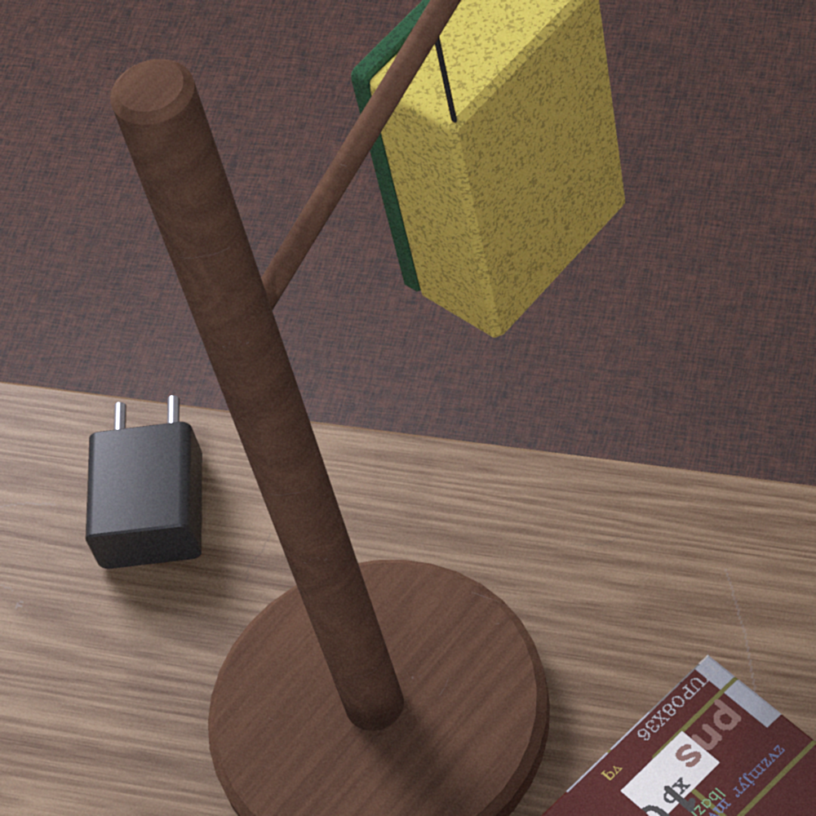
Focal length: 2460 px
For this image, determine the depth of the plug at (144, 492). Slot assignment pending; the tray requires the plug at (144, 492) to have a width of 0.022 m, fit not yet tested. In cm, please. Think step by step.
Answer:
True size ≈ 3.9 cm
Endpoints: (87, 482), (201, 482)
Size in the image = 201 - 87 = 114 px
Distance = focal length × true size / size in the image = 2460 × 3.9 / 114 = 84.2 cm
